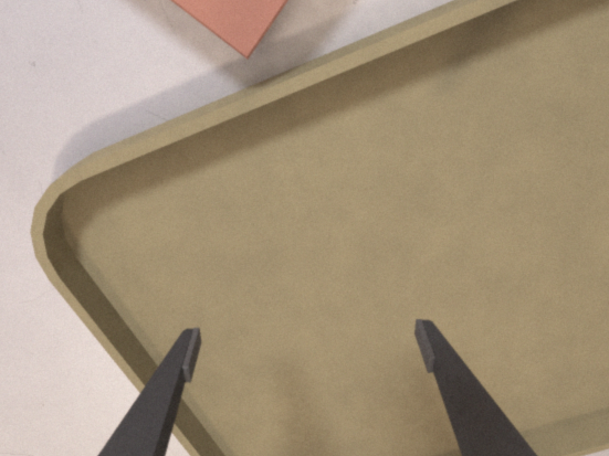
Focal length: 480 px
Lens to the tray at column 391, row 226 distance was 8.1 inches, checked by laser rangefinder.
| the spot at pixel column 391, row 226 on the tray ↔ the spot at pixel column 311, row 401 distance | 4.3 inches |
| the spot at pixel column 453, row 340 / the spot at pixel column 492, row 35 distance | 5.5 inches |
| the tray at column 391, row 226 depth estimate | 8.1 inches |
